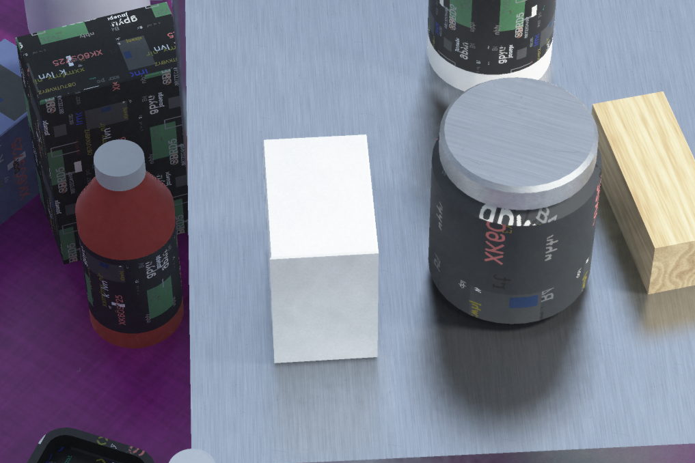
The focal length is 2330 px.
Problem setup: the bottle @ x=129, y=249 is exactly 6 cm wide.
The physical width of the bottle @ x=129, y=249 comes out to 6 cm.
